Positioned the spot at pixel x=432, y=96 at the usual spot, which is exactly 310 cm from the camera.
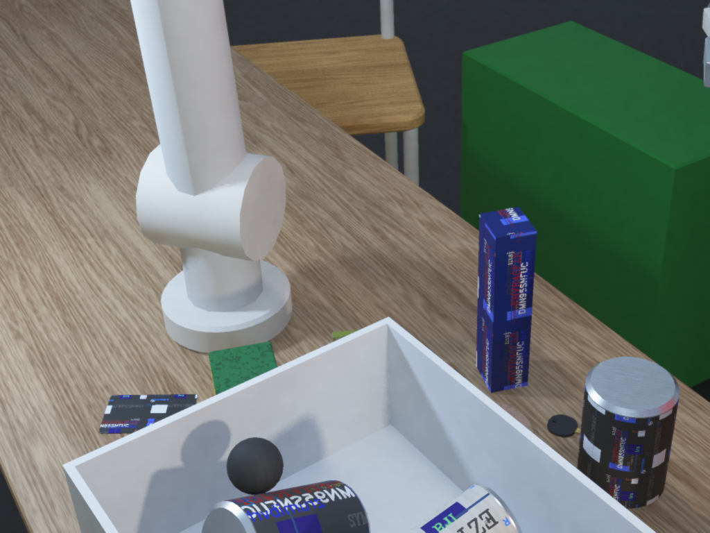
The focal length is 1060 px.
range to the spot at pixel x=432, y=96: 310 cm
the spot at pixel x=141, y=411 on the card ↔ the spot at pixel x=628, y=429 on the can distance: 45.8 cm
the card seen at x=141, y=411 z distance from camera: 101.6 cm
